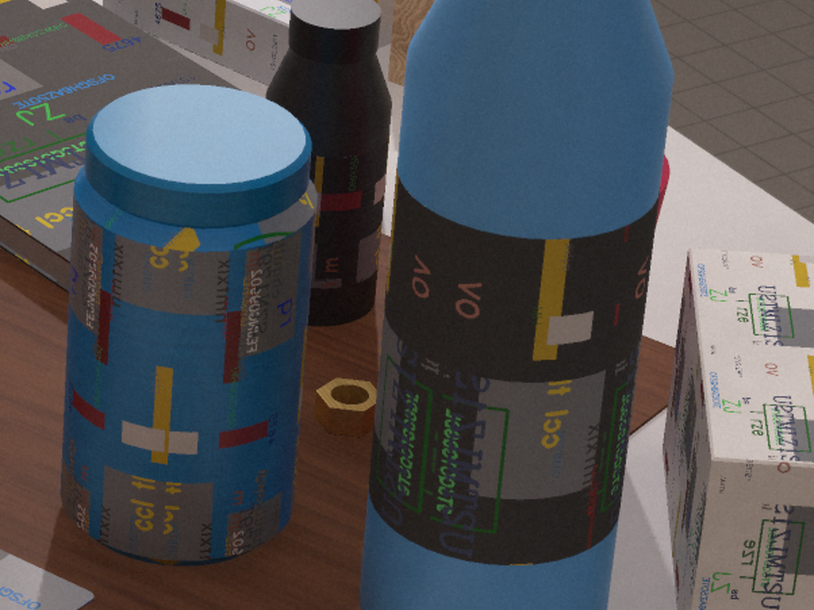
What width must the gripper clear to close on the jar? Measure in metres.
0.07

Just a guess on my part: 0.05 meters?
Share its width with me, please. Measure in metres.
0.07

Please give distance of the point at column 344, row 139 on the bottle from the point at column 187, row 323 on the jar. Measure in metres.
0.17

